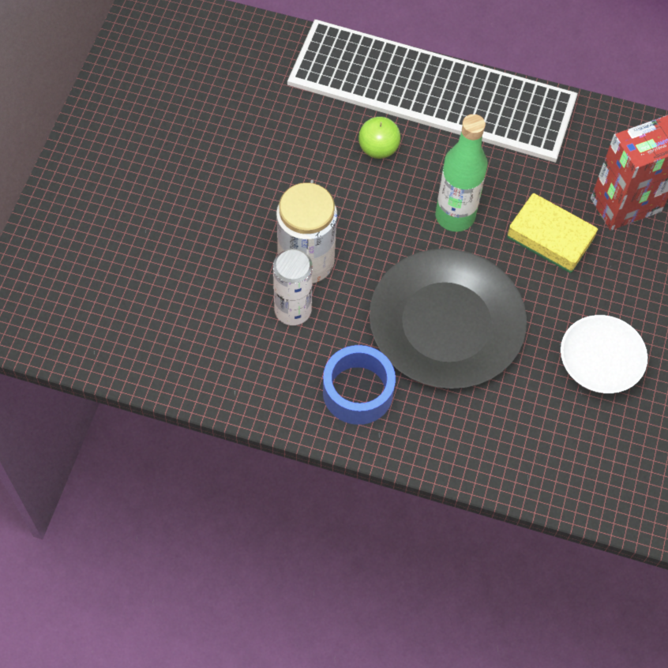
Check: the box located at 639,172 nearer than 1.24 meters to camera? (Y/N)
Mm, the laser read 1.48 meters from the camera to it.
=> N
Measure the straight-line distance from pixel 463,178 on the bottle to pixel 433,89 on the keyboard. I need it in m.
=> ~0.22 meters
